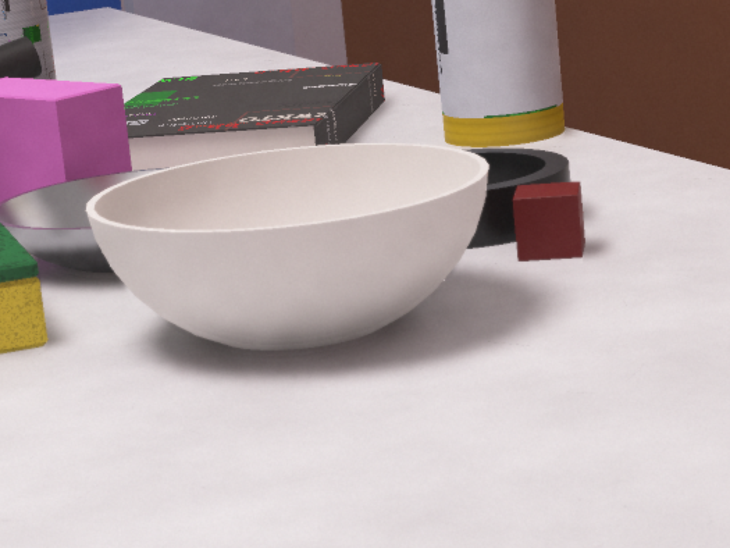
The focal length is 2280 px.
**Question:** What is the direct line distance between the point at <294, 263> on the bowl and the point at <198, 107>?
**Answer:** 47.6 centimeters

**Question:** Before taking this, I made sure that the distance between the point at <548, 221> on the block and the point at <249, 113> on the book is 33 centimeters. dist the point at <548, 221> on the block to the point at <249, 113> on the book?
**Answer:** 33 centimeters

